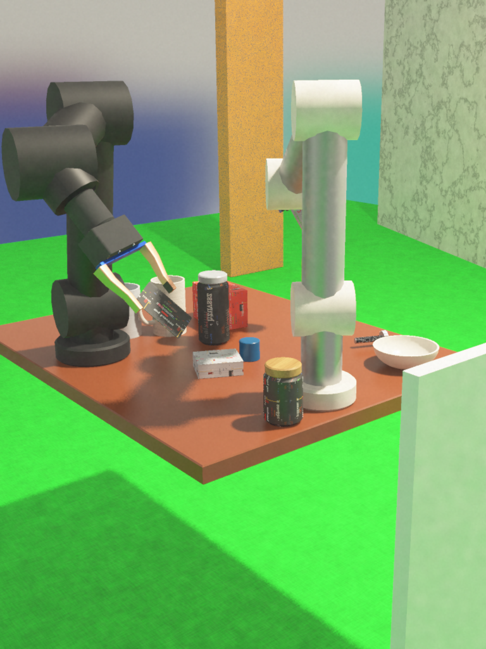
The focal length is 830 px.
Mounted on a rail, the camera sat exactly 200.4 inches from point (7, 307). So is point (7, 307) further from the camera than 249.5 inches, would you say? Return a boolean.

false

